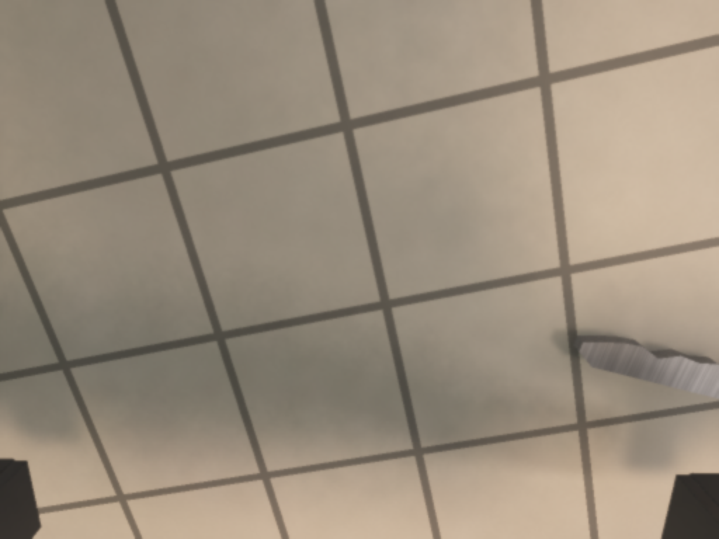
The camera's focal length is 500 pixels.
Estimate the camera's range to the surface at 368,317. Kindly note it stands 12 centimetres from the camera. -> 12 centimetres.
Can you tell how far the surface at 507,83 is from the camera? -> 10.3 centimetres.
